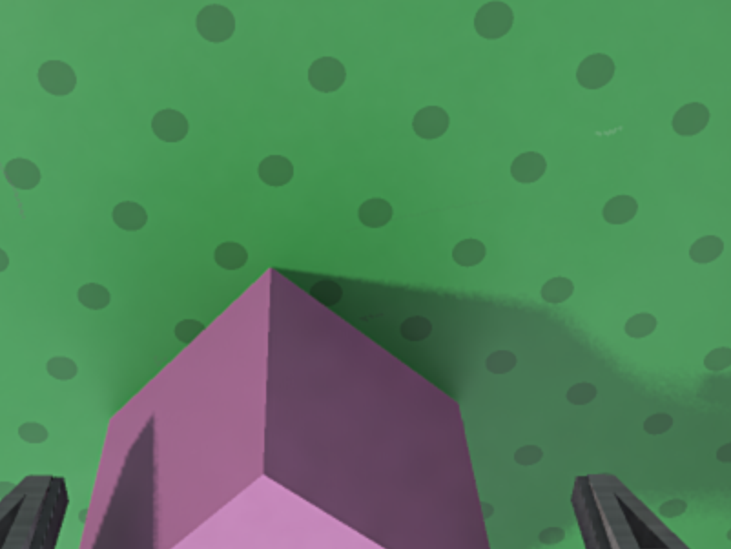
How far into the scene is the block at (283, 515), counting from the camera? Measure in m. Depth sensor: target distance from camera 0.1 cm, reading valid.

0.1 cm can't be right. It looks like about 0.103 m.

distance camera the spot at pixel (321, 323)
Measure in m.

~0.133 m

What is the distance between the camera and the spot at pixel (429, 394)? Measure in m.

~0.144 m

